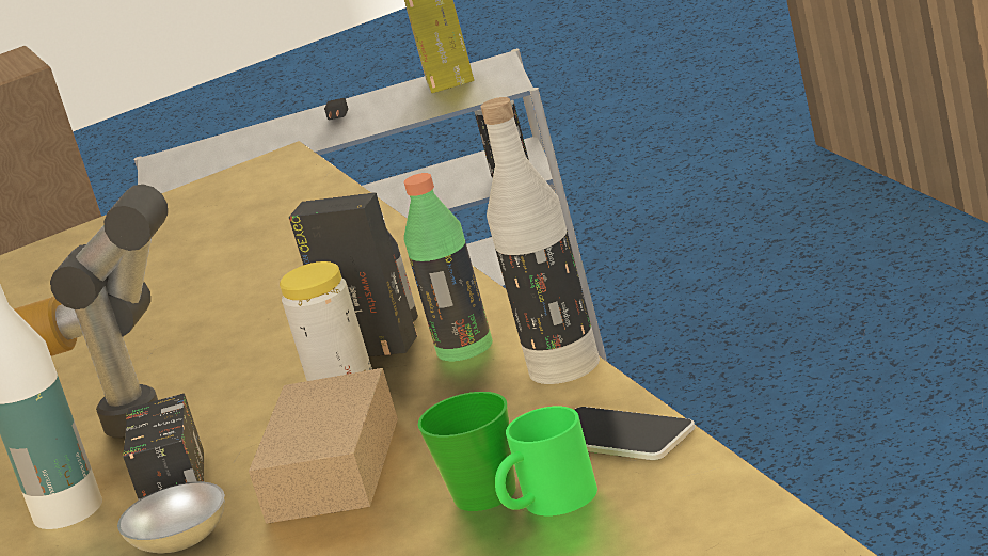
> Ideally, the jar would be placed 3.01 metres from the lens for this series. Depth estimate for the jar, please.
2.61 metres
